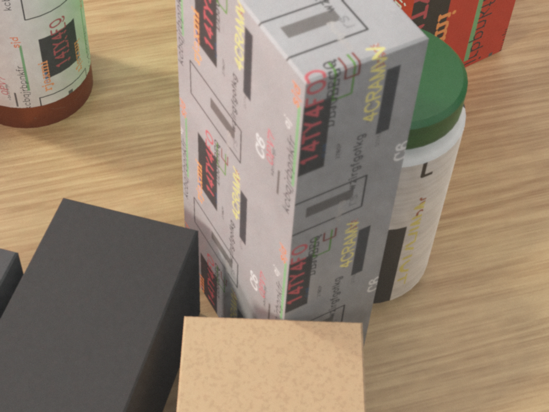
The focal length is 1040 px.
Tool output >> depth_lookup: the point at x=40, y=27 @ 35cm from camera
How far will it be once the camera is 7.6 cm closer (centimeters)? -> 27.4
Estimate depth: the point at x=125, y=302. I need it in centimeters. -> 28.6
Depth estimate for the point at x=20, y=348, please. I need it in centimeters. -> 27.5
